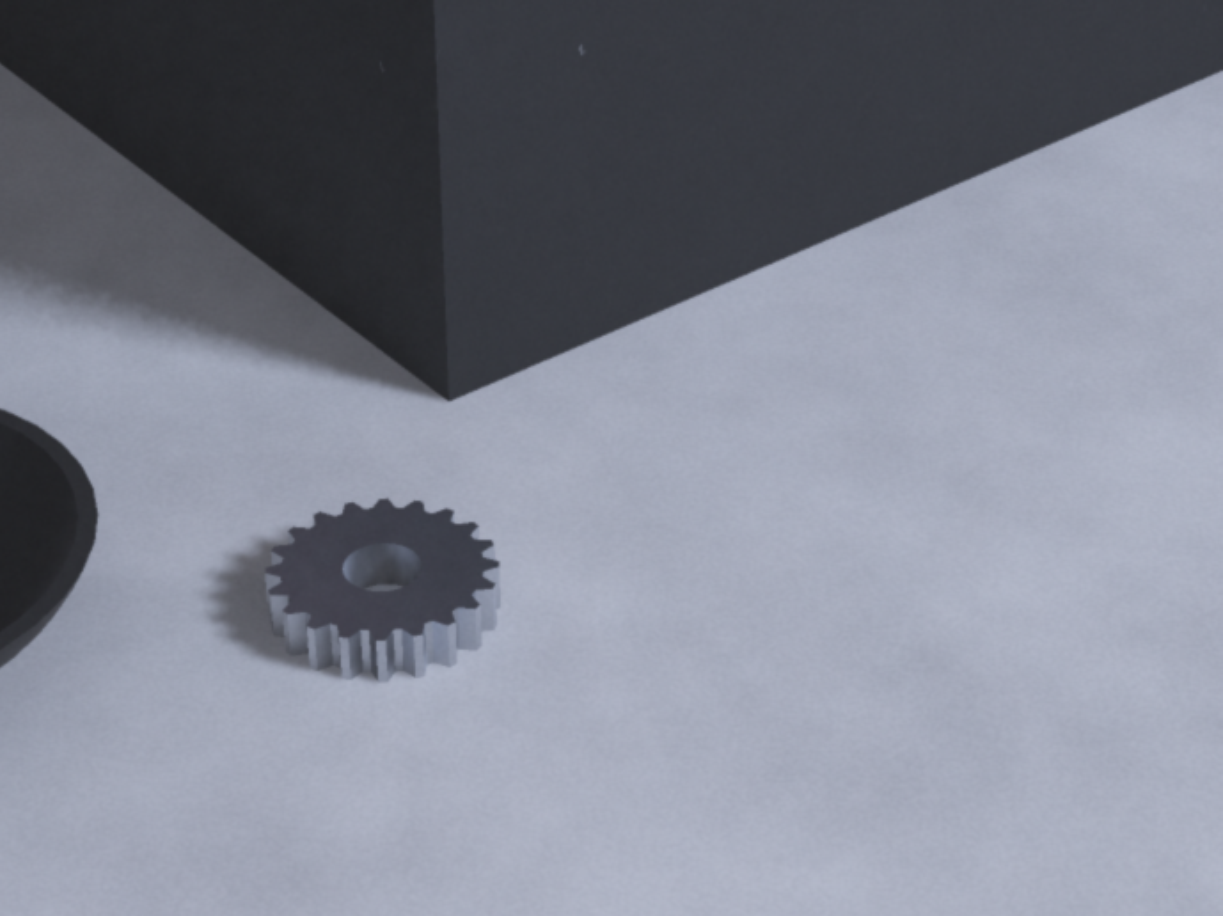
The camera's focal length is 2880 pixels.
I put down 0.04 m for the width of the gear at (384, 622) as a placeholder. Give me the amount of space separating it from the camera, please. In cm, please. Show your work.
Real span ~ 3.5 cm
Edge pixels: (269, 601), (499, 578)
Span in the image = sqrt((499 - 269)**2 + (601 - 578)**2) = 231 px
Distance from the camera = focal length * real span / span in the image = 2880 * 3.5 / 231 = 43.6 cm
